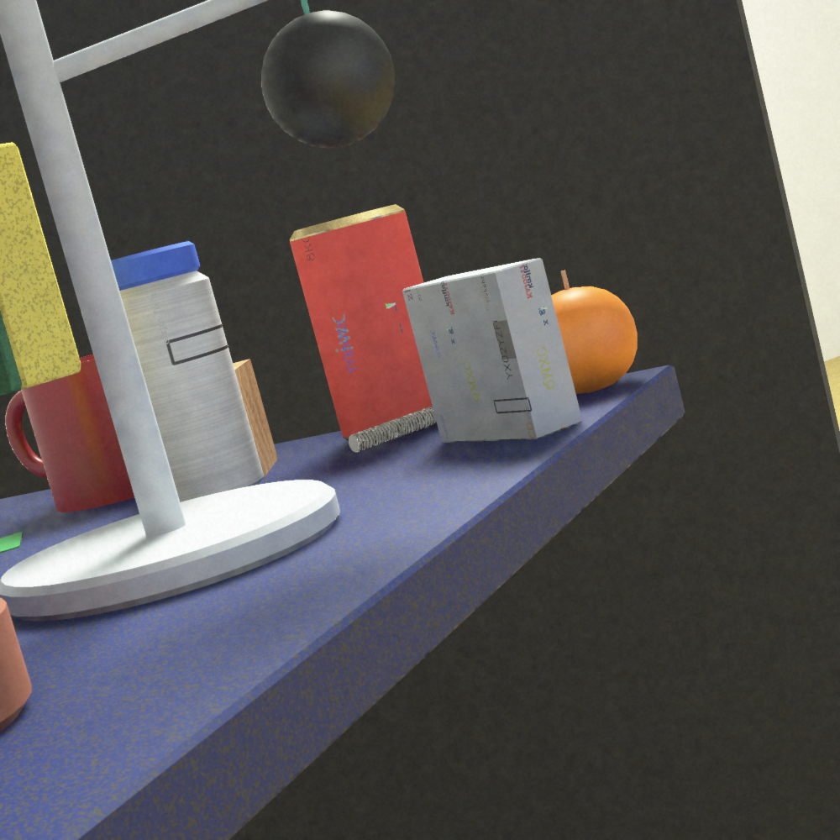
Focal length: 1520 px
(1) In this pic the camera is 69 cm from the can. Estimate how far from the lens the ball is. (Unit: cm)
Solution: 52.2 cm.
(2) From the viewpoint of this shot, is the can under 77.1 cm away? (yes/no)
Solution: Yes.
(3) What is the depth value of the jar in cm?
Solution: 62.1 cm.
